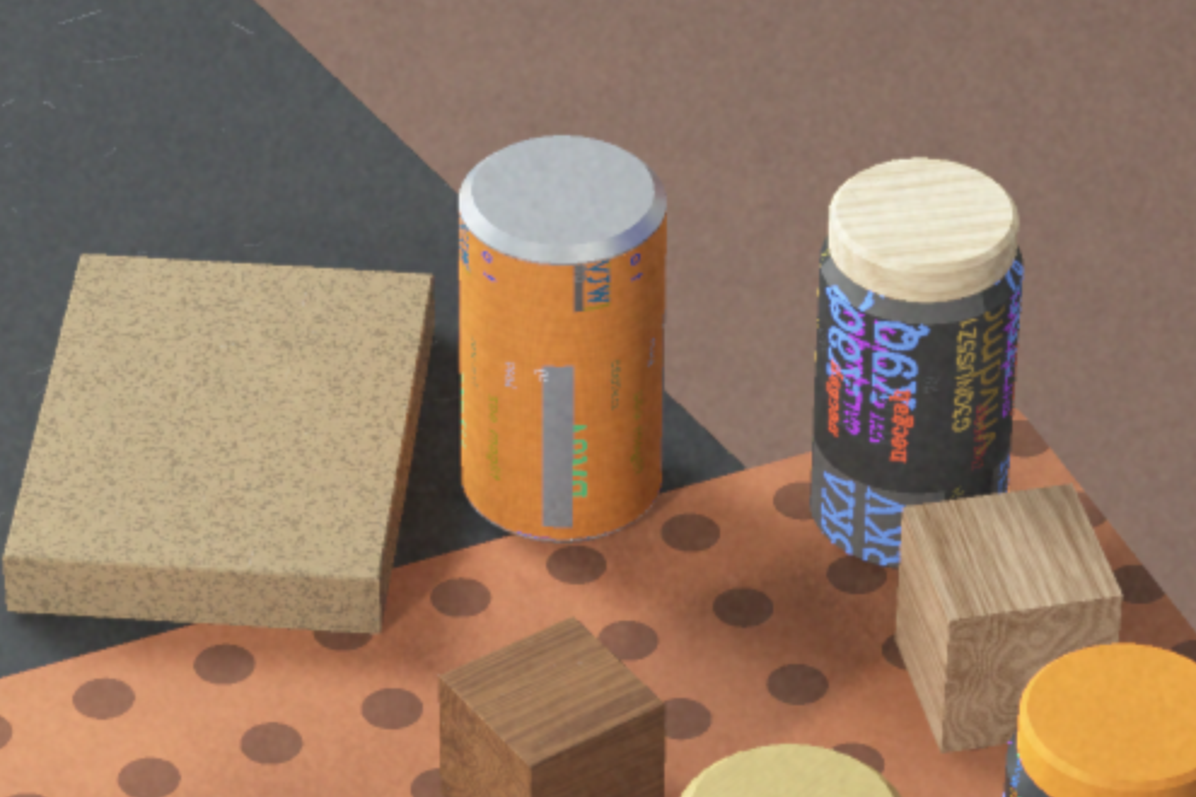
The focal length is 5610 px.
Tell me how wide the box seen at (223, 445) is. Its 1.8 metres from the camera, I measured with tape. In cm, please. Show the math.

Distance = 180.0 cm, as given
Edge pixels: (37, 431), (411, 454)
Apparent size = √((411 − 37)² + (454 − 431)²) = 375 px
Physical size = distance × apparent size ÷ focal length = 180.0 × 375 ÷ 5610 = 12.0 cm
